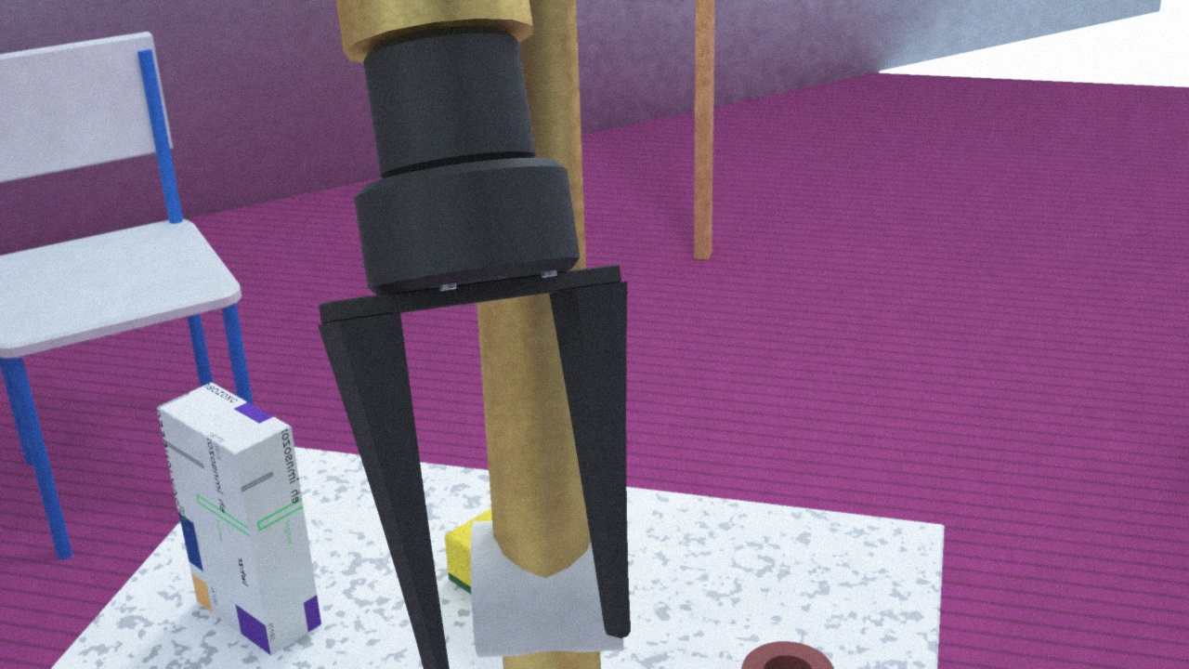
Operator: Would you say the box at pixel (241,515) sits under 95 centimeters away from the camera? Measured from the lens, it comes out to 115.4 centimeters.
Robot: no
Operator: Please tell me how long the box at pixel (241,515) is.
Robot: 24.4 centimeters
